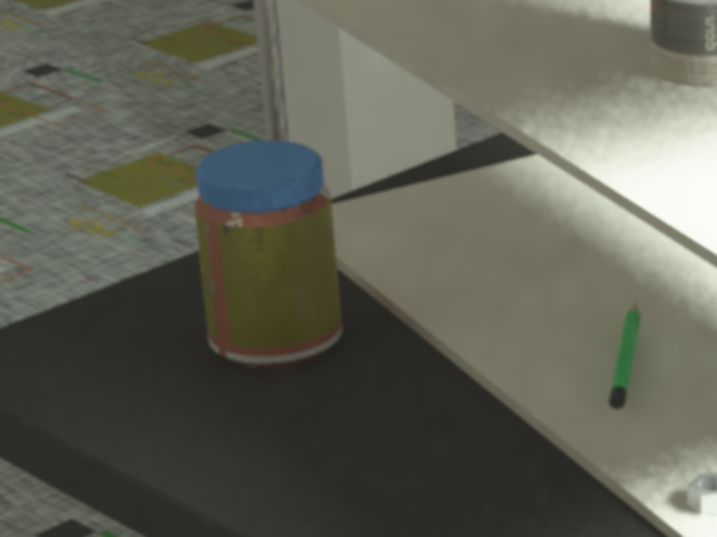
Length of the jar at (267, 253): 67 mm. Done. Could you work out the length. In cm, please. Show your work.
Real size: about 6.7 cm (from the question)
So the length is 6.7 cm.
